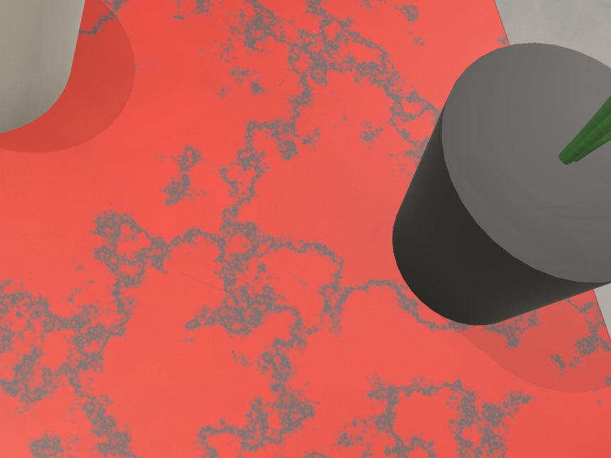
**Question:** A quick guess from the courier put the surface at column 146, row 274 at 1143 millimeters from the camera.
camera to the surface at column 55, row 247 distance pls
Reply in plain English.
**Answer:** The surface at column 55, row 247 has a depth from the camera of 422 millimeters.

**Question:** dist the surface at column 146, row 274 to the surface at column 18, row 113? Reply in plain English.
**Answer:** The straight-line distance between the surface at column 146, row 274 and the surface at column 18, row 113 is 77 millimeters.

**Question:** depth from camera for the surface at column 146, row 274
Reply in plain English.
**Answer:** The distance between the lens and the surface at column 146, row 274 is 428 millimeters.

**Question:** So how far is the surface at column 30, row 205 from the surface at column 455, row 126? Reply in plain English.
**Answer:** In the real scene, the surface at column 30, row 205 and the surface at column 455, row 126 are separated by 161 millimeters, point to point.

